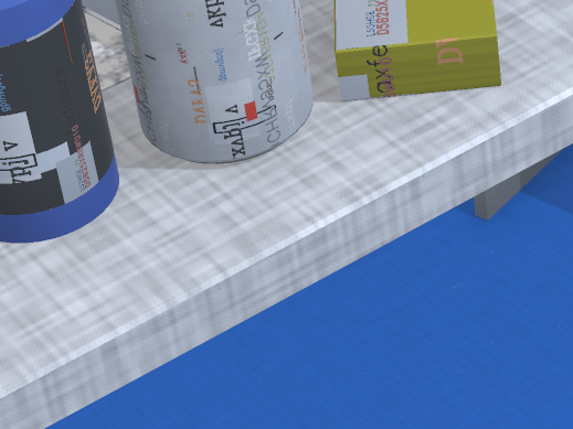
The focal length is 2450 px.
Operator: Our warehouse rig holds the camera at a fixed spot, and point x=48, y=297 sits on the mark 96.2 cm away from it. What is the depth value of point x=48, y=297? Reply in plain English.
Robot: The z-distance from the camera to point x=48, y=297 is 96.2 cm.
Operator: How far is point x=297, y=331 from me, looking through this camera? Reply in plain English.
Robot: The distance between the lens and point x=297, y=331 is 219.8 cm.
